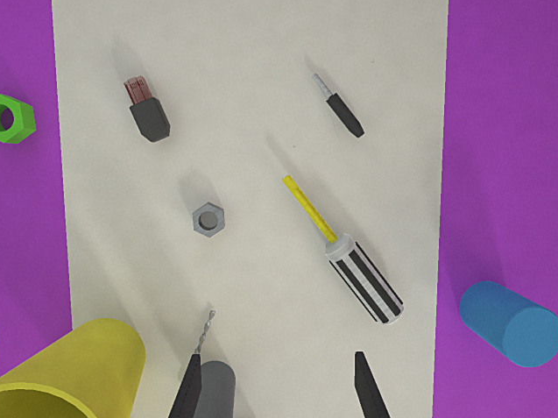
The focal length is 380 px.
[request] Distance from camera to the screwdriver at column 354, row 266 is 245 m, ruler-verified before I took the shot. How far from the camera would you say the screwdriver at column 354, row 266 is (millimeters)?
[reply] I think there's been a mix-up: it looks like 245mm, not 245 m.
